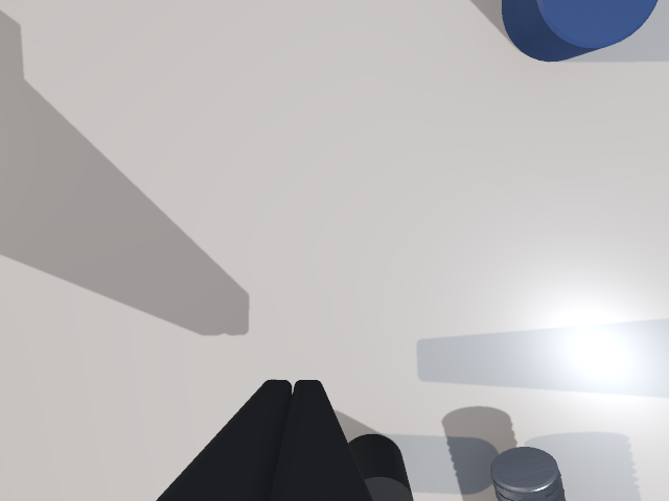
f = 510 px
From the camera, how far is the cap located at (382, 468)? Looks like 149 millimetres.
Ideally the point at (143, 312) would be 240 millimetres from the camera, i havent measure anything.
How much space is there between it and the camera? I'd say 155 millimetres.
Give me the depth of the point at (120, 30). 138 millimetres from the camera.
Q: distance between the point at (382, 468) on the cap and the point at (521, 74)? I get 119 millimetres.
